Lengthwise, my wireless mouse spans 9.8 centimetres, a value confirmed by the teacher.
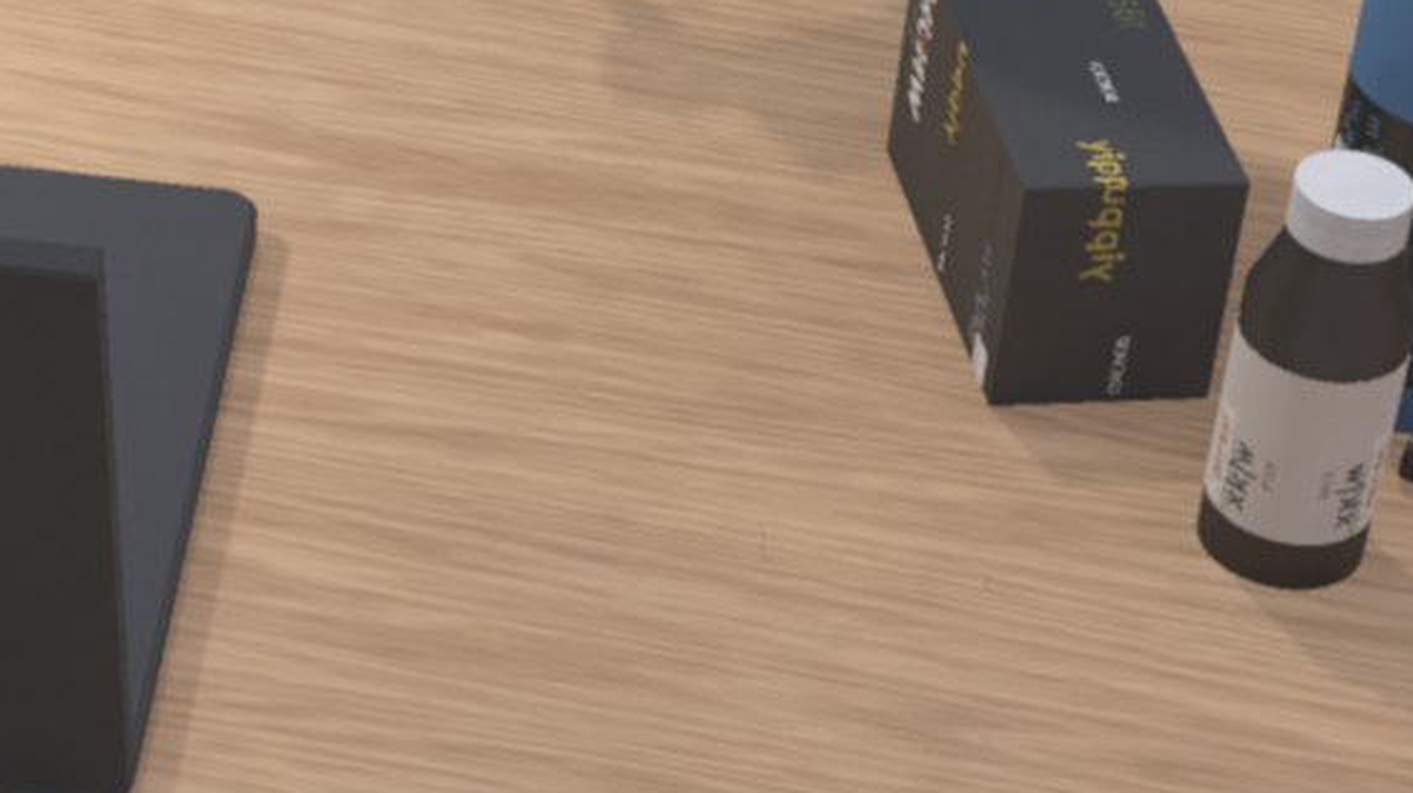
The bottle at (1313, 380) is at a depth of 117.1 centimetres.
